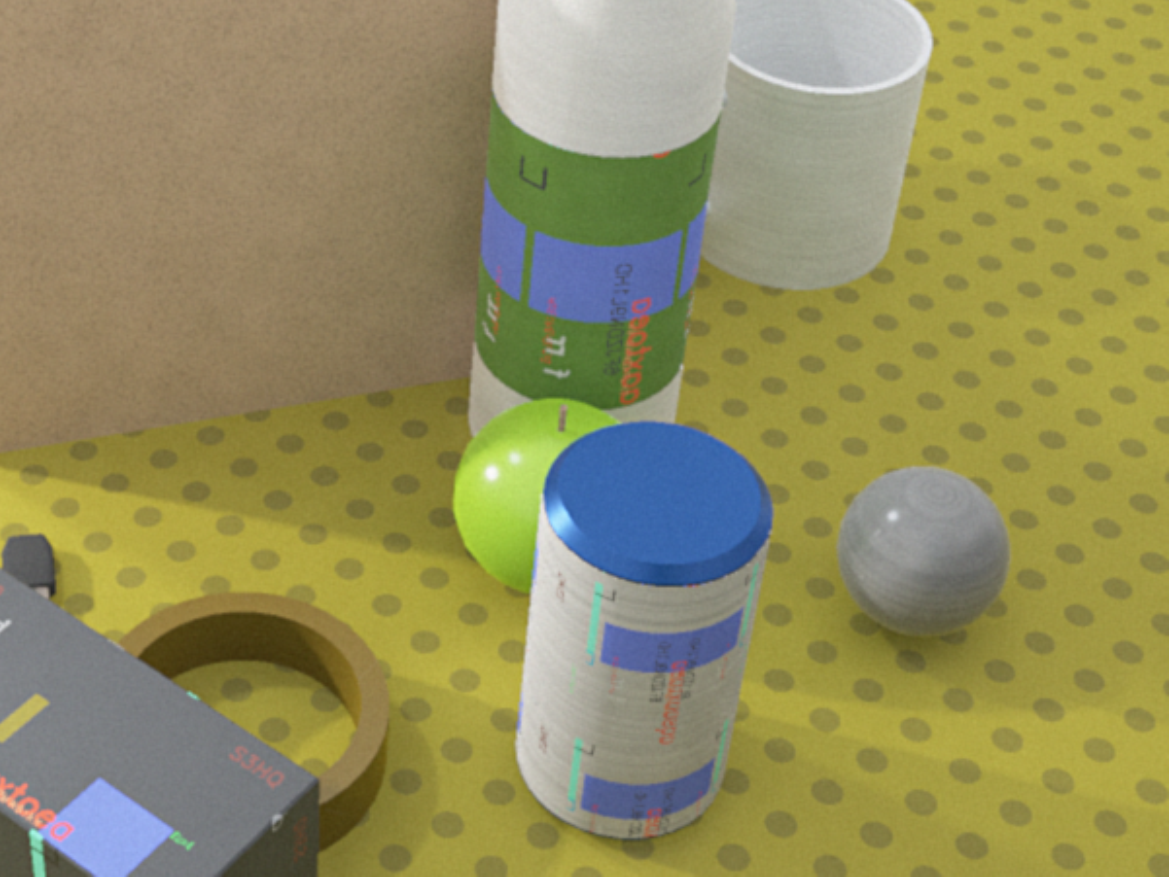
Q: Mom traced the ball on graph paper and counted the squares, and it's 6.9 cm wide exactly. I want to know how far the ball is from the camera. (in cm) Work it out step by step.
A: Actual size = 6.9 cm (your figure)
Edge pixels: (862, 491), (983, 612)
Size in pixels = sqrt((983 - 862)^2 + (612 - 491)^2) = 171 px
Focal length ≈ 2320 px
Distance = focal length * actual size / size in pixels = 2320 * 6.9 / 171 = 93.6 cm
